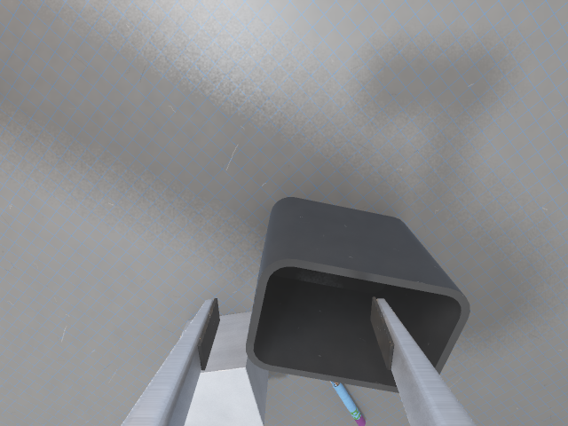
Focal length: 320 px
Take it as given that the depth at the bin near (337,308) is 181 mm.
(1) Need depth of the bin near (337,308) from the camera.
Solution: 181 mm
